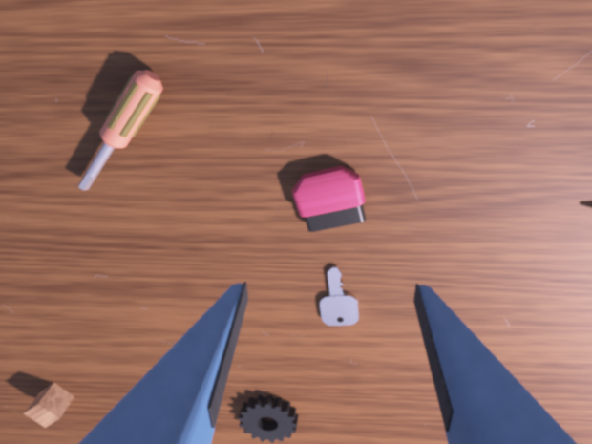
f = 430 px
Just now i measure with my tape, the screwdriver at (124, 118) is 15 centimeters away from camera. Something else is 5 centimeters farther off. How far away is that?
20 centimeters
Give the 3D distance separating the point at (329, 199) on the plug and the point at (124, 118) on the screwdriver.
about 7.6 centimeters
